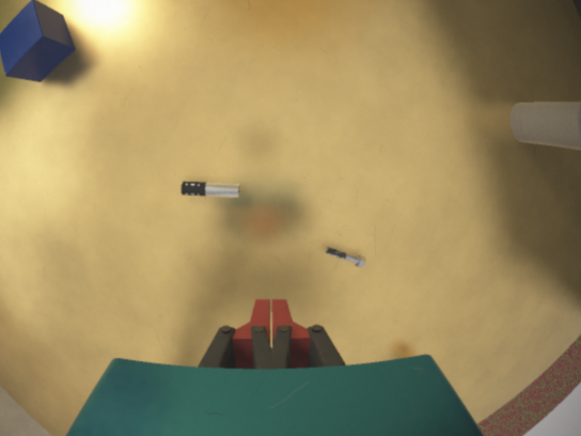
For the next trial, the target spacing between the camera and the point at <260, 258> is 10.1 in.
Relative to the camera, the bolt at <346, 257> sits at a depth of 9.1 in.
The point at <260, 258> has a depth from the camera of 9.1 in.
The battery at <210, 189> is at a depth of 7.9 in.
